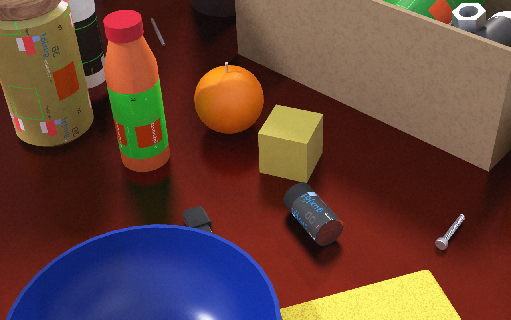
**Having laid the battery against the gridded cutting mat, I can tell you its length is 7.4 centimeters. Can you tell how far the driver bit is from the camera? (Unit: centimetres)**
113.1

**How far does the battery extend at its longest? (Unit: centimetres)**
7.4

